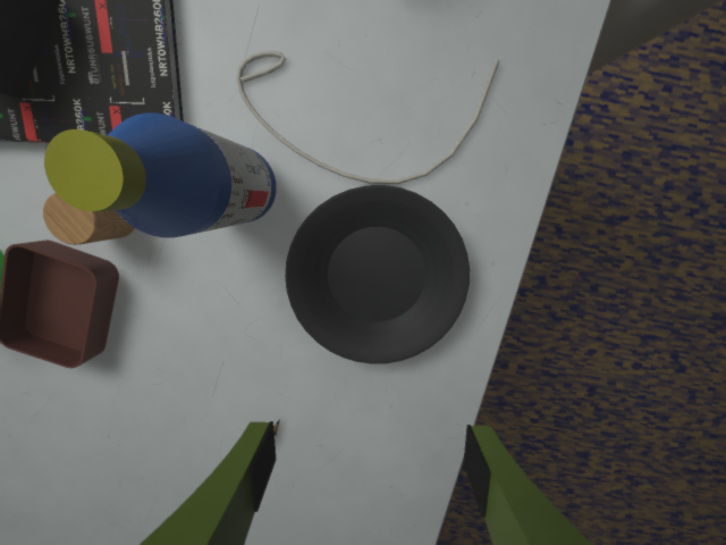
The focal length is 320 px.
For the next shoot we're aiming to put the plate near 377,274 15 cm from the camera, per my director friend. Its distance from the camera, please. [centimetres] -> 27.9 cm from the camera.
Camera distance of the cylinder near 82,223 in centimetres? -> About 23.4 cm.
